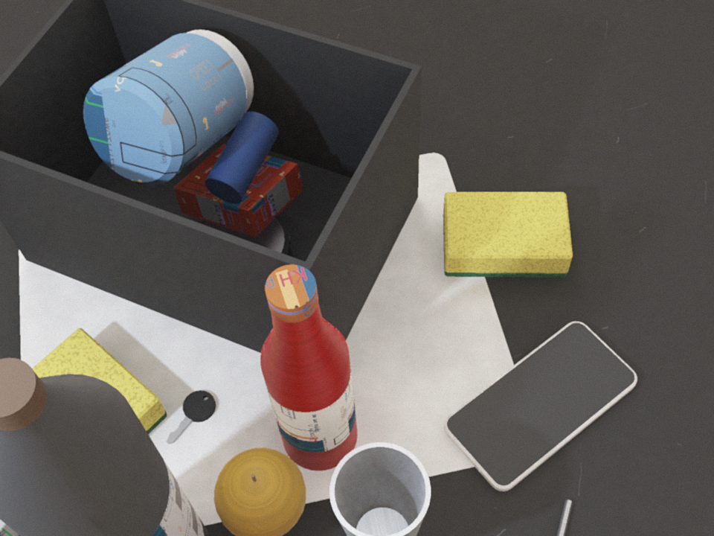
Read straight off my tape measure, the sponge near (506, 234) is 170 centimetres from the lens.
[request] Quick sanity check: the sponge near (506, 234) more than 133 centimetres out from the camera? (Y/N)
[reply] Y
